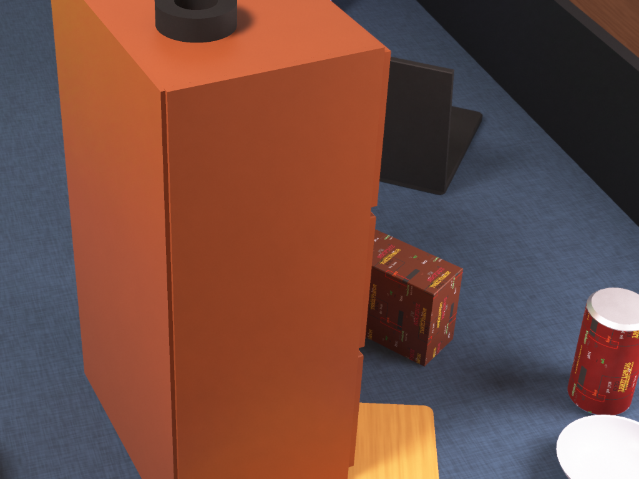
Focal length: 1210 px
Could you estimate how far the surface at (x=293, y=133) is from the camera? Depth: 88.3 centimetres.
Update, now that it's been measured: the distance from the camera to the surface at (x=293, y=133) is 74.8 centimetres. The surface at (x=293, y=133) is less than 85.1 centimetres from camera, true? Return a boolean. True
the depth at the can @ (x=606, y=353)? Depth: 100.5 centimetres.
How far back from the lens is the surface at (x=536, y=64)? That's 143.4 centimetres.
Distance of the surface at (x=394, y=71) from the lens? That's 121.3 centimetres.
